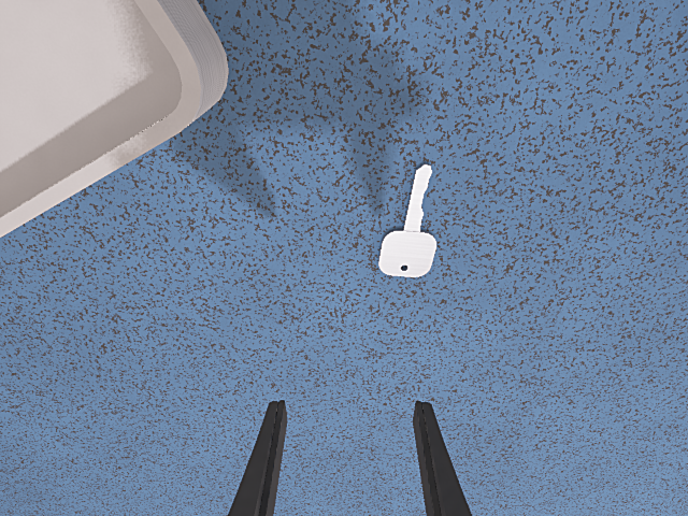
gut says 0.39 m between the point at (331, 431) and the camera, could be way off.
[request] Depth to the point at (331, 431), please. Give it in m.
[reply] Roughly 0.286 m.
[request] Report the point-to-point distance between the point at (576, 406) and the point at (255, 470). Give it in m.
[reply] Roughly 0.253 m.
